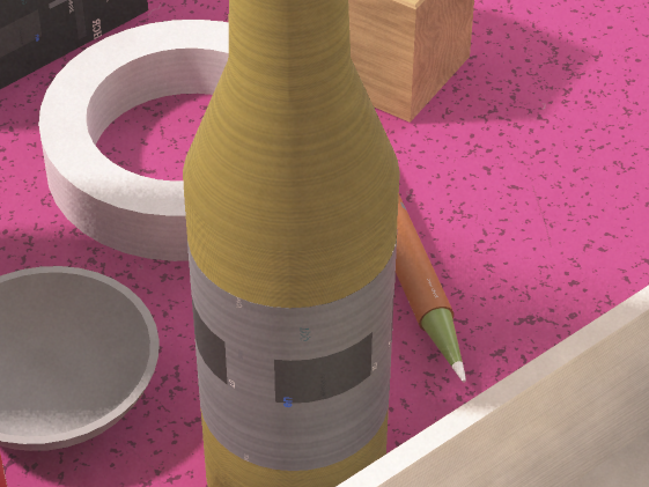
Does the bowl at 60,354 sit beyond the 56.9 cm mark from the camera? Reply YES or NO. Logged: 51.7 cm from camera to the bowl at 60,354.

NO

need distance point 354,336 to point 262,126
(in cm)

It comes to 6.6 cm.

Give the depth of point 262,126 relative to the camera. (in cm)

It's 37.8 cm away.

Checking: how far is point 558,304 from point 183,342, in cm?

I get 11.6 cm.

